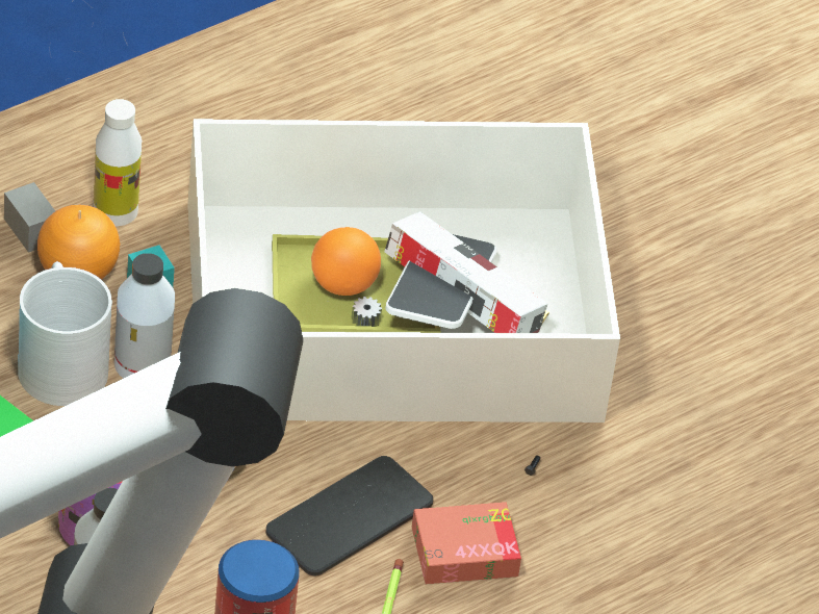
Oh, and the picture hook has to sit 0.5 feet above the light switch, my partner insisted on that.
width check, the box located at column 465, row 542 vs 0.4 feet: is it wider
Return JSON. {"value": false}
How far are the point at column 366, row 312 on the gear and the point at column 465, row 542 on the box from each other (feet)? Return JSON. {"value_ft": 1}
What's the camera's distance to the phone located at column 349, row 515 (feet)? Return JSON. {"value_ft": 12.4}
